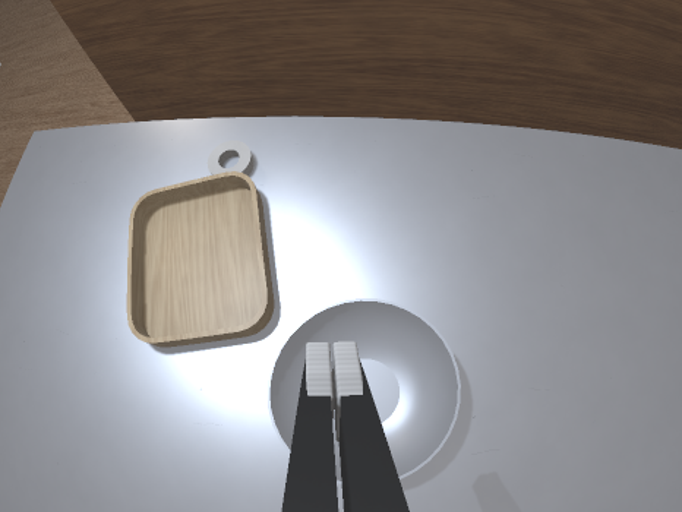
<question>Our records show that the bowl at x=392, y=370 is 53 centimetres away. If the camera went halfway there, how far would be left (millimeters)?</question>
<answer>265 mm</answer>
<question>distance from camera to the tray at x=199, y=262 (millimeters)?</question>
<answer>Roughly 607 mm</answer>
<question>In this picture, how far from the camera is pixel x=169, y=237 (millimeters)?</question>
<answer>Roughly 626 mm</answer>
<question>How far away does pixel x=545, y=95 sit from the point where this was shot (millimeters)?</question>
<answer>Roughly 955 mm</answer>
